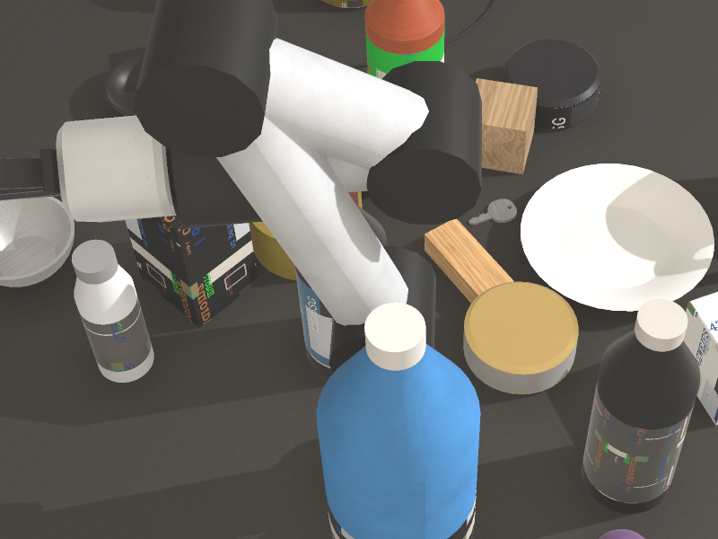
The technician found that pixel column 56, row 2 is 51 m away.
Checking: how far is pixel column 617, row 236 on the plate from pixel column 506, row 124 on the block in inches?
5.1 in
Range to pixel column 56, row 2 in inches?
That 51 m doesn't fit this picture. I'd estimate 50.6 in.
